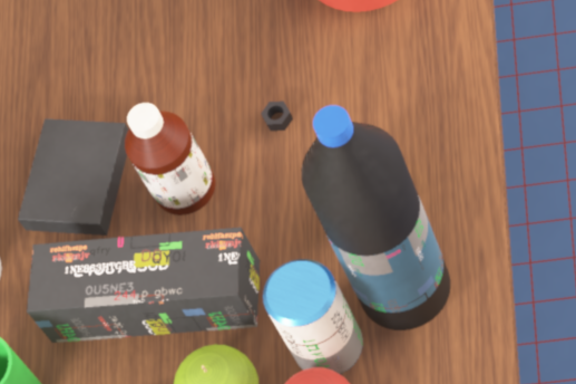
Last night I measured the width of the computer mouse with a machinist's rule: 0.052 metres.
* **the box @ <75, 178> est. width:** 0.09 metres
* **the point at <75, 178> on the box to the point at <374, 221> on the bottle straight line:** 0.43 metres
